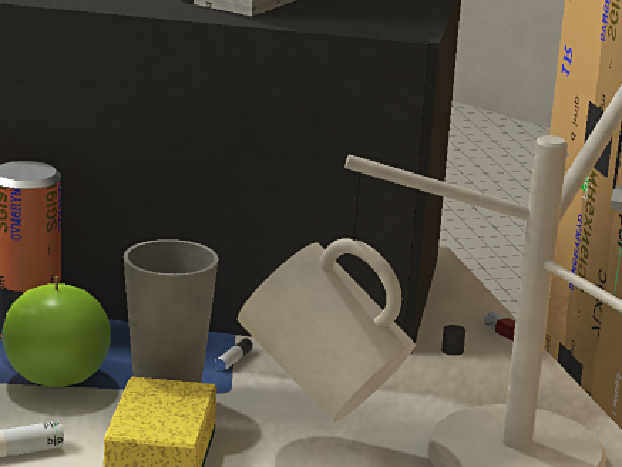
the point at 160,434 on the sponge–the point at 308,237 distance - 25.9 cm.
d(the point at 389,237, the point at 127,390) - 25.1 cm.
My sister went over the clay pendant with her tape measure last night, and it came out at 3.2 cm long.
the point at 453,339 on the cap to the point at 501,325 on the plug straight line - 5.9 cm.
